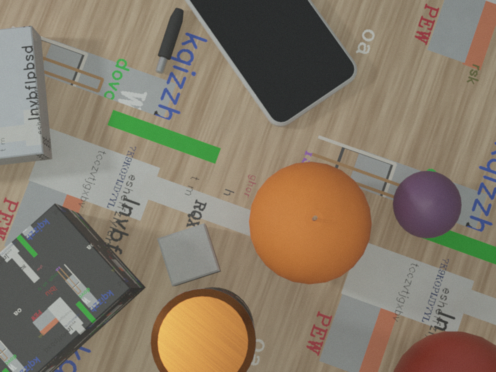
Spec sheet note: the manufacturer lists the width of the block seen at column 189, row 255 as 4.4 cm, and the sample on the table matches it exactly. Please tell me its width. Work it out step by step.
Real size = 4.4 cm (from the question)
No estimate is needed, so the answer is 4.4 cm.
